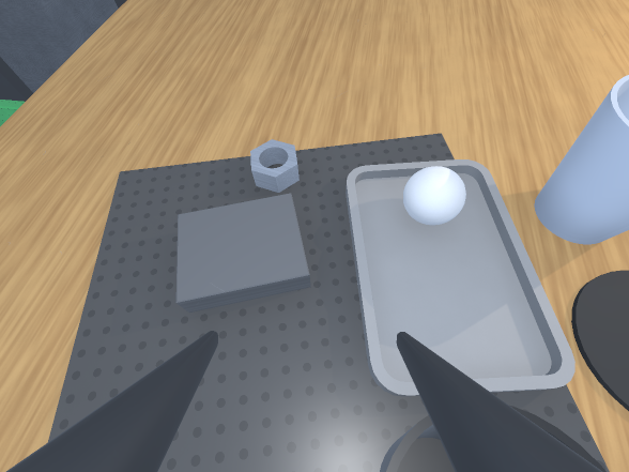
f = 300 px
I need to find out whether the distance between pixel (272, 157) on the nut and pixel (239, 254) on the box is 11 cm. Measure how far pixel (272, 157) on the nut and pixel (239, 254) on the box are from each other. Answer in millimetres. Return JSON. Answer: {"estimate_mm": 107}
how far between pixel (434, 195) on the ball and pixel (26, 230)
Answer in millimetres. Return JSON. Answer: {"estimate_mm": 331}
